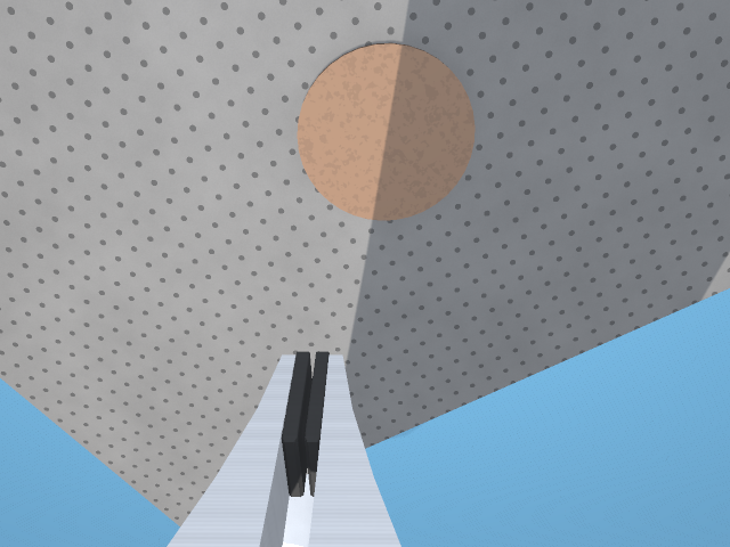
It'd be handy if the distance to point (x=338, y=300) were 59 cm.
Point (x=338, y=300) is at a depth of 38 cm.
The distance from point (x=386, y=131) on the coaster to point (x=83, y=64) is 17 cm.
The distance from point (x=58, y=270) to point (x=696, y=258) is 43 cm.
